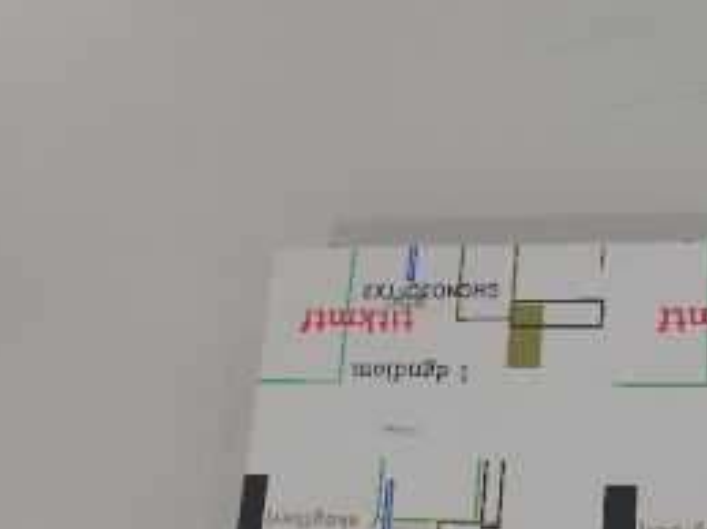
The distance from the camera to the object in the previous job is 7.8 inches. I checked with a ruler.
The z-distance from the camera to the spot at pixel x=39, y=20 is 14.2 inches.
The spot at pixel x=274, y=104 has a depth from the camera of 12.9 inches.
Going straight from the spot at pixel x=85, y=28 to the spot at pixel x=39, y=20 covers 0.6 inches.
